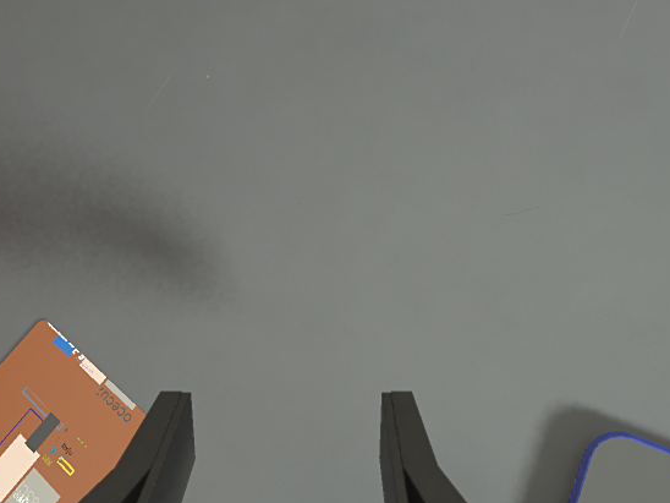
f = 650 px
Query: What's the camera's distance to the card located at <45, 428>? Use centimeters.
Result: Roughly 23.9cm
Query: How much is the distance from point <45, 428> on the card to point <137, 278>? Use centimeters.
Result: Roughly 6.3cm
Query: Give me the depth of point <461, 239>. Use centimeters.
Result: Roughly 23.2cm
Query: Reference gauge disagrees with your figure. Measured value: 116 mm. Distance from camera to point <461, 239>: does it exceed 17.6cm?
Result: No
